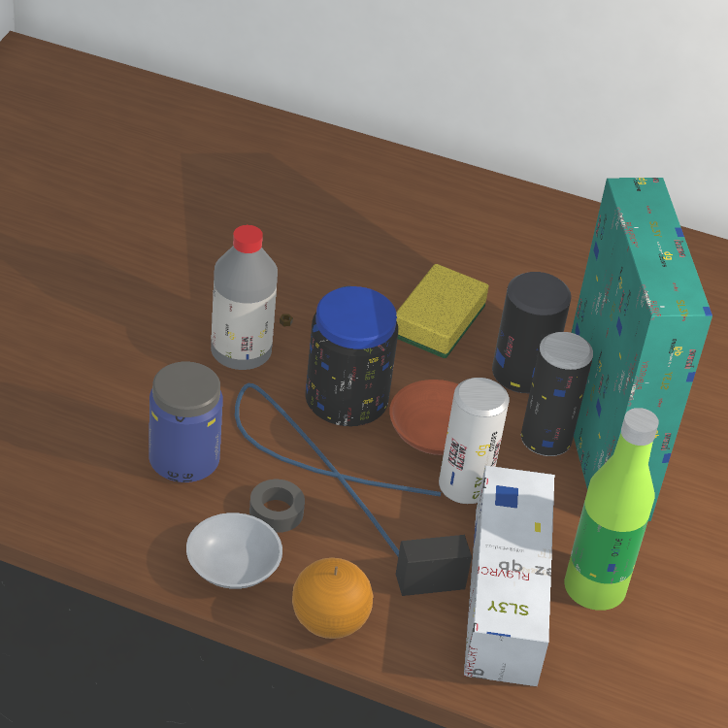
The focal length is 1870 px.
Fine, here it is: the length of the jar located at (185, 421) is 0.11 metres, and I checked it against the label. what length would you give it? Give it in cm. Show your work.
Real span = 11.0 cm (your figure)
So the length is 11.0 cm.
